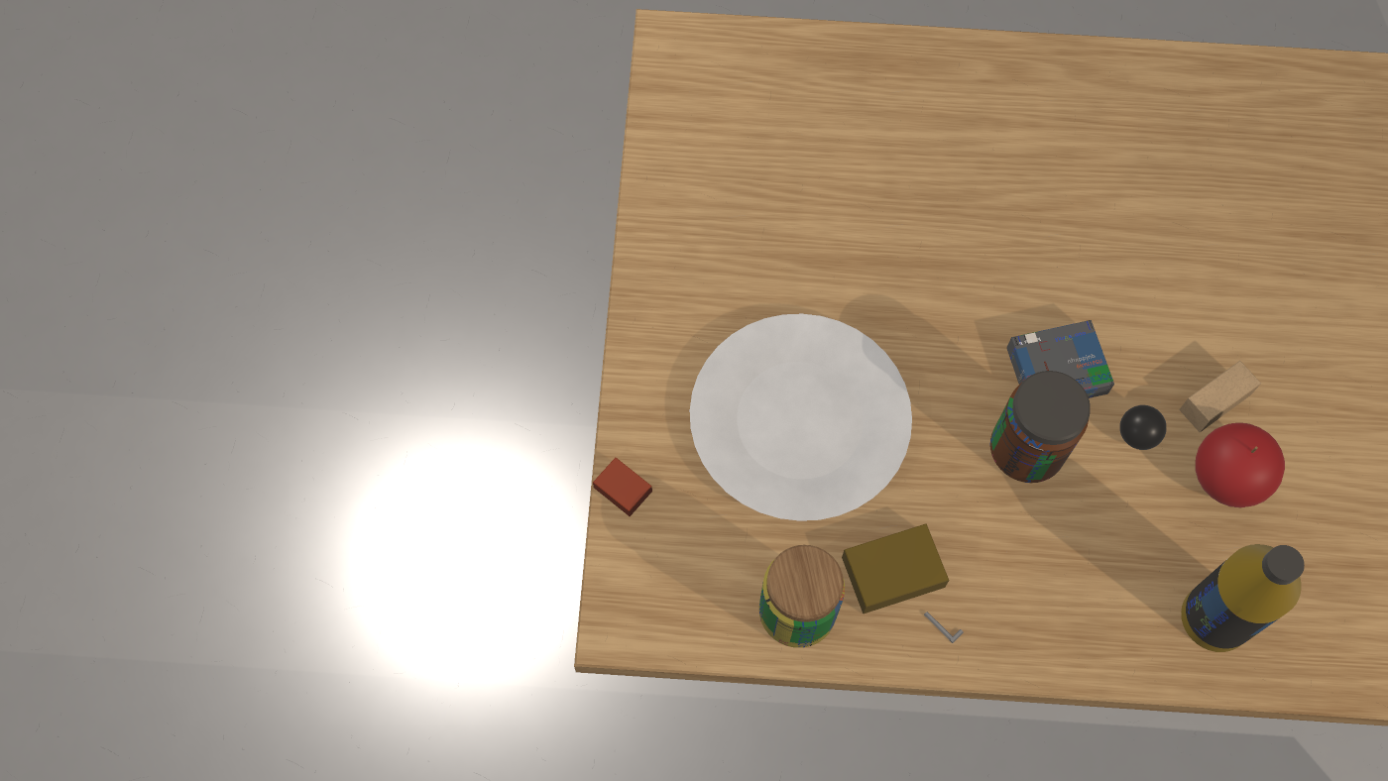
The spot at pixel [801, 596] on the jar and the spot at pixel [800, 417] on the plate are 23 cm apart.
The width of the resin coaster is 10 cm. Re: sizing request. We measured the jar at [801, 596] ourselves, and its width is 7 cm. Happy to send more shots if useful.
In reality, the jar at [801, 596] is 7 cm wide.
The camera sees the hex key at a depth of 150 cm.
